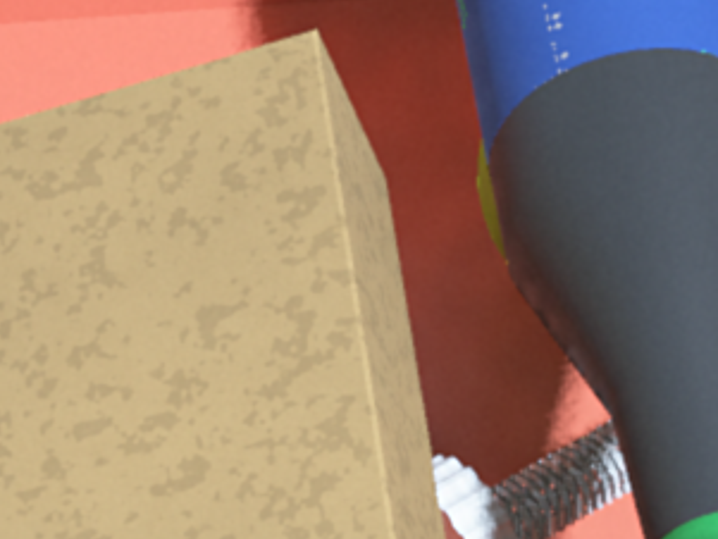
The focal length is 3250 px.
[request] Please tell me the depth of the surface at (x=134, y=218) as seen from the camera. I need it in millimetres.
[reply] 597
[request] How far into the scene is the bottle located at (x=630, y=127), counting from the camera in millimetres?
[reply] 622
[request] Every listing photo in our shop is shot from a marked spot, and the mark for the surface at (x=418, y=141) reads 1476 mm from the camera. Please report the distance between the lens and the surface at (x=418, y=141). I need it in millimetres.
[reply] 1476
